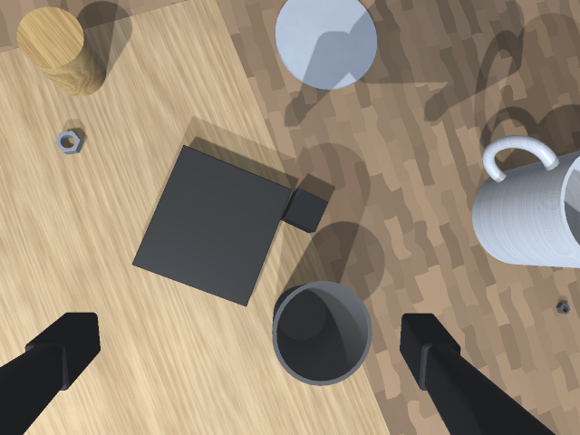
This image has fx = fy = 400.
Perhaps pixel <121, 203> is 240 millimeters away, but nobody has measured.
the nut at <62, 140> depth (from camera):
321 millimeters
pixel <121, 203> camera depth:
329 millimeters
